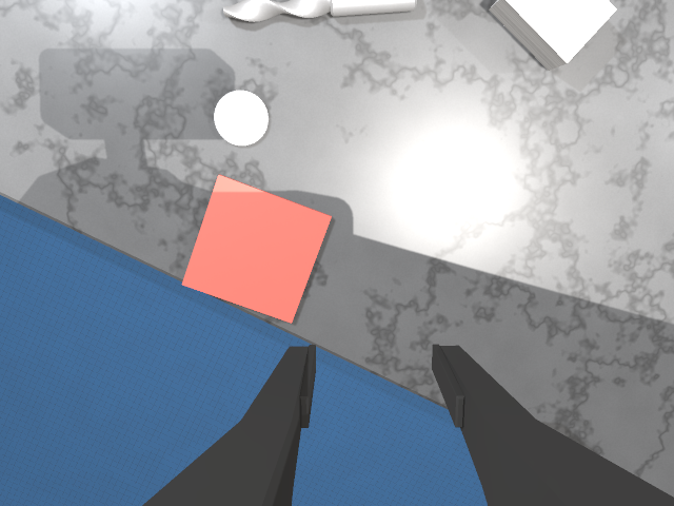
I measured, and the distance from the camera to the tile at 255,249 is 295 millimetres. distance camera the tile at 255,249 295 millimetres.
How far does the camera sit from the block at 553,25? 258 millimetres.
